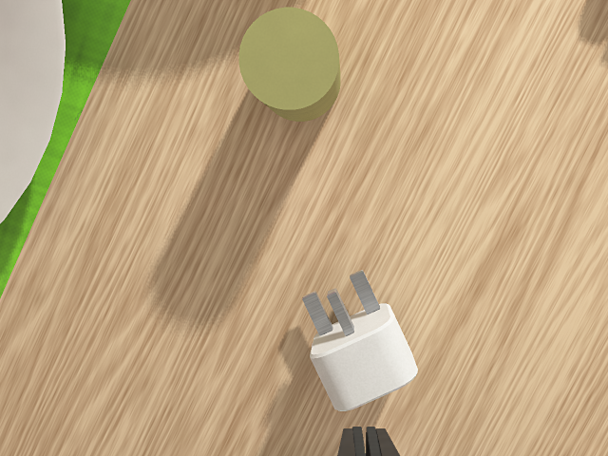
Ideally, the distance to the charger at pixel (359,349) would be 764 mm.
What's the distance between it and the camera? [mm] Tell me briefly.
The camera is 226 mm from the charger at pixel (359,349).
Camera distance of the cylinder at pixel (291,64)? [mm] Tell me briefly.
Somewhere near 211 mm.
